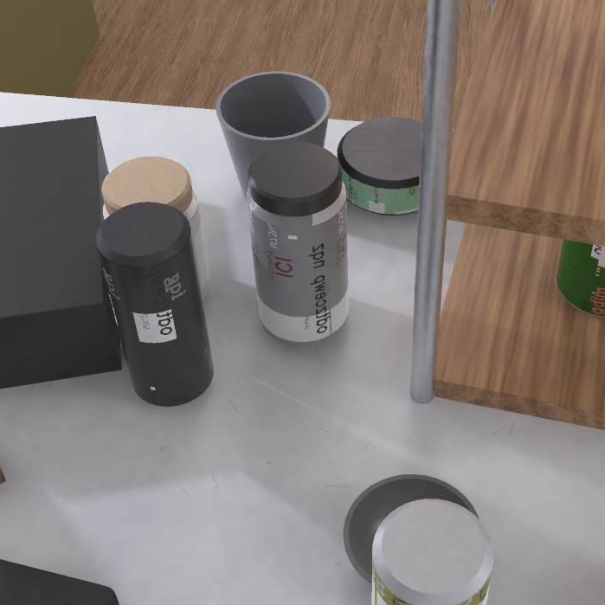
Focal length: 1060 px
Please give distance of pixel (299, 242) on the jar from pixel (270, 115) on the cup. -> 21.1 cm.
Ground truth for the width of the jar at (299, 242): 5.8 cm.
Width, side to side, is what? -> 5.8 cm.
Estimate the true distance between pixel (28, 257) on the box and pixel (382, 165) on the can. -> 26.1 cm.
